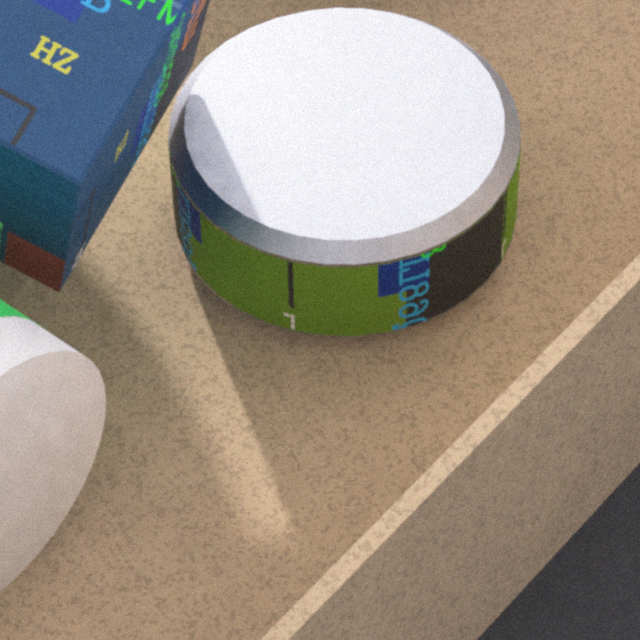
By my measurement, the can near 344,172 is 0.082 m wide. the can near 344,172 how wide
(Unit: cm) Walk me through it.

Real size = 8.2 cm, as given
No estimate is needed, so the answer is 8.2 cm.
